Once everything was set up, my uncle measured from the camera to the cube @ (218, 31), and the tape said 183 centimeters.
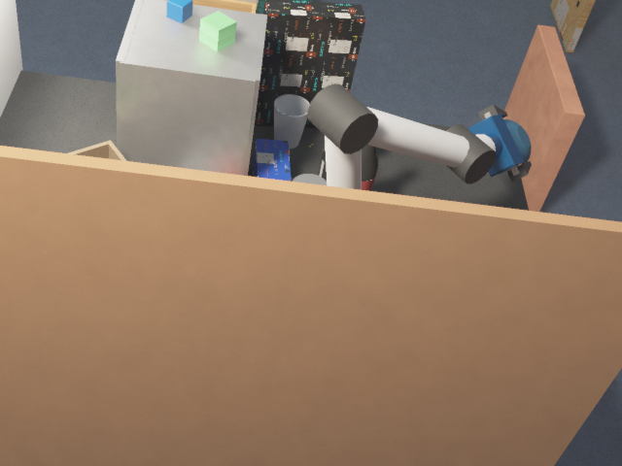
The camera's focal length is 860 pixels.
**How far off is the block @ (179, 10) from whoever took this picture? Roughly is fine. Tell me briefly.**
190 centimeters from the camera.

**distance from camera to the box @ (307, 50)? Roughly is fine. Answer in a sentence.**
It's 219 centimeters away.

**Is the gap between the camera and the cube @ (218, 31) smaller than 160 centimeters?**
No

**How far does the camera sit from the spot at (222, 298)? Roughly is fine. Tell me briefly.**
155 centimeters.

